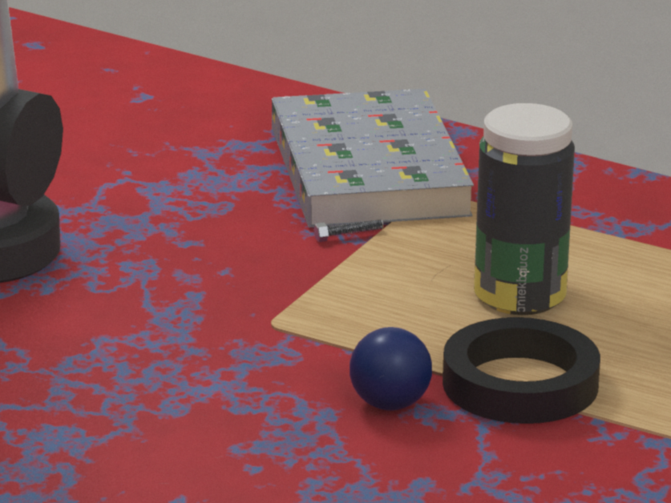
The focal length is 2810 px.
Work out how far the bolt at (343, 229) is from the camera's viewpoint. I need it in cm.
Around 214 centimetres.
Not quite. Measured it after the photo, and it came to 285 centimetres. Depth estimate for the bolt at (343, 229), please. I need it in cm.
285 centimetres.
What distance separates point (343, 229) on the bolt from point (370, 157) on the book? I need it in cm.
Around 12 centimetres.
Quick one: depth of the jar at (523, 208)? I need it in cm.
Around 265 centimetres.
